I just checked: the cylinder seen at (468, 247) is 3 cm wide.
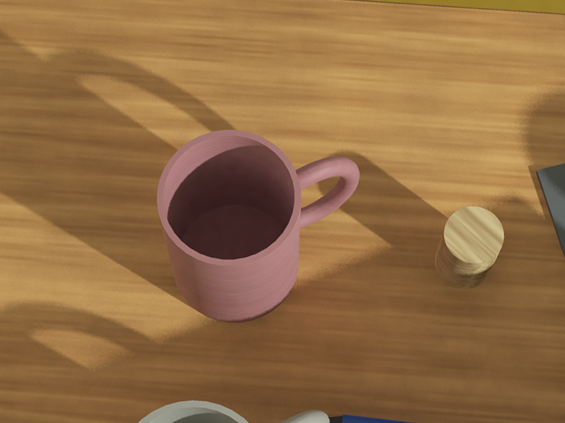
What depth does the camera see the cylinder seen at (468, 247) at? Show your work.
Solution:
Real span ≈ 3.0 cm, as given
Endpoints: (441, 238), (496, 257)
Span in the image = √((496 − 441)² + (257 − 238)²) = 58 px
Focal length ≈ 1510 px
Depth = focal length × real span ÷ span in the image = 1510 × 3.0 ÷ 58 = 78.1 cm
